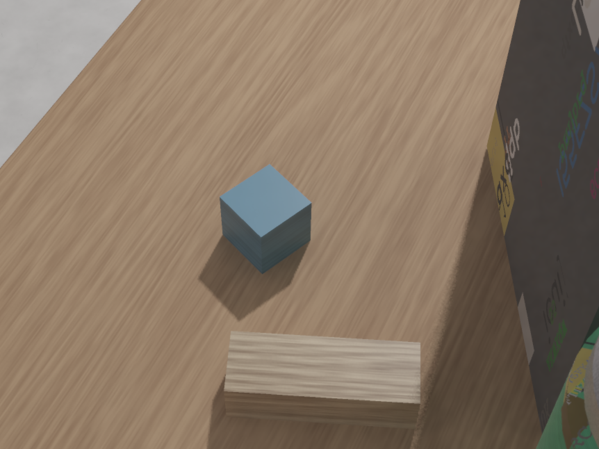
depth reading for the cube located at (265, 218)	0.469 meters
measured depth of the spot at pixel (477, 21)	0.585 meters
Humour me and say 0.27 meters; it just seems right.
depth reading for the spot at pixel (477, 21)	0.585 meters
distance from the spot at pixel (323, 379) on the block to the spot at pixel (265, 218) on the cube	0.079 meters
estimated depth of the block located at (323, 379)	0.43 meters
